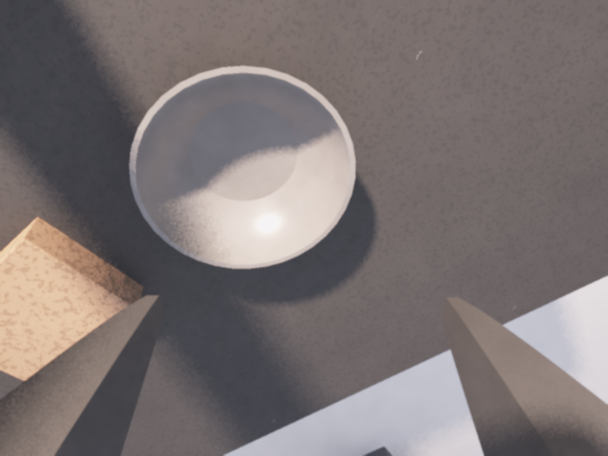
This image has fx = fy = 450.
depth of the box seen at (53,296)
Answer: 29.1 cm
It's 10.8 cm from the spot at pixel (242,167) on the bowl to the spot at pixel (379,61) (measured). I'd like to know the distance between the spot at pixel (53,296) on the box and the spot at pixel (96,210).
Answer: 6.5 cm
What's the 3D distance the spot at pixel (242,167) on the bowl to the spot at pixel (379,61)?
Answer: 10.8 cm
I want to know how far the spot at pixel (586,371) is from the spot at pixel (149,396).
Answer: 199.5 cm
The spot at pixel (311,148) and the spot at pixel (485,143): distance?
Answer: 12.7 cm
